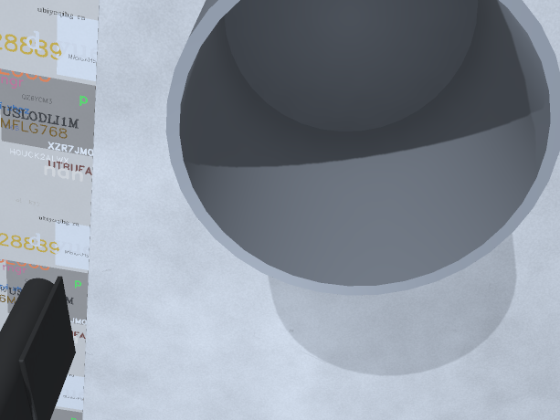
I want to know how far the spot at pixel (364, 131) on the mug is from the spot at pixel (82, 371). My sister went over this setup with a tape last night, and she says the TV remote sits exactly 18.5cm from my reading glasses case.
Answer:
17.4cm.
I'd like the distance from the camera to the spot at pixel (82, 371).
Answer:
33.4cm.
